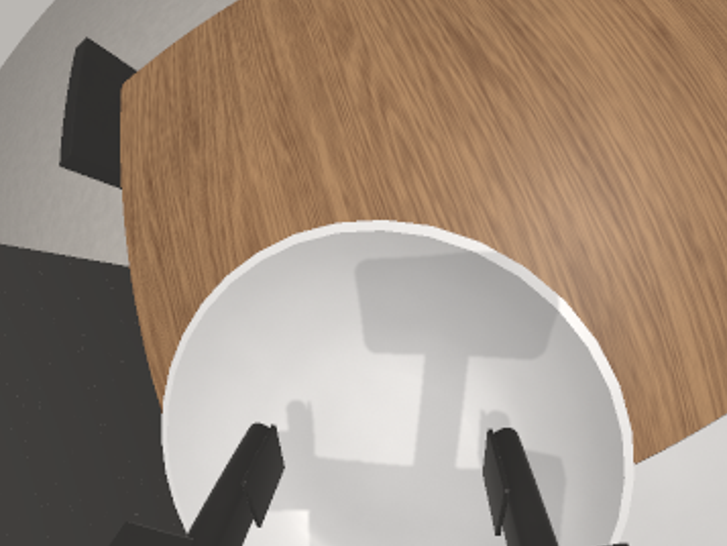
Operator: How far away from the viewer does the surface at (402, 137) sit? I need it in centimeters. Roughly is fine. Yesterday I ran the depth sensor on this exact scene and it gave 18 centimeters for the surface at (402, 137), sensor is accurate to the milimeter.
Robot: 18 centimeters
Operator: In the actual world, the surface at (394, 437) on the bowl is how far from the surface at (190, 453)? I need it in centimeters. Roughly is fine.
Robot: About 9 centimeters
